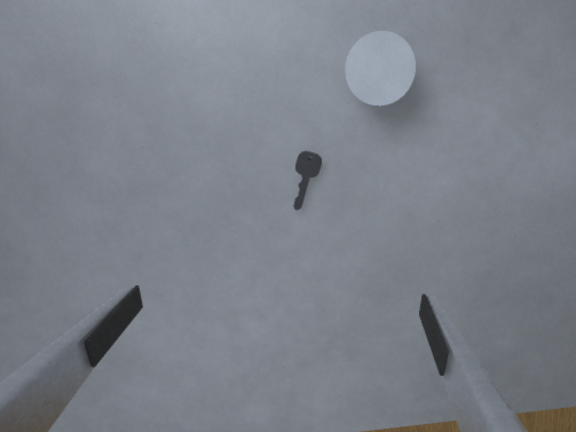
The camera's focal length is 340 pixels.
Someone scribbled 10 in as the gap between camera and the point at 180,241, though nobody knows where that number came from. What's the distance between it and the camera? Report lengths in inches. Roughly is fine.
13 in
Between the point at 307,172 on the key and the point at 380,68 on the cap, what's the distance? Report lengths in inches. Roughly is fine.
4 in
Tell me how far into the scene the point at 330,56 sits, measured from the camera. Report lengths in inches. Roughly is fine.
9 in
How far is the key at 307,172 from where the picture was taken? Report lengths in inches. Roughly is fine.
11 in
